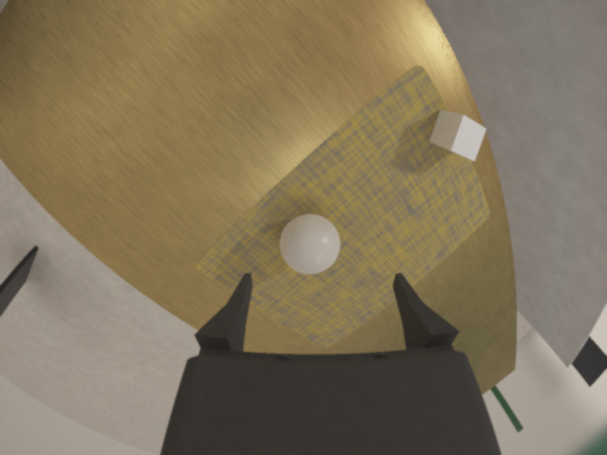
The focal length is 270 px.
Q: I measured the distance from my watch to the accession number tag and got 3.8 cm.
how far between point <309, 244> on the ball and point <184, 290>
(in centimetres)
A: 19.7
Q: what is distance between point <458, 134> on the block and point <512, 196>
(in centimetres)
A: 64.2
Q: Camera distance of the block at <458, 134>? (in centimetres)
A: 26
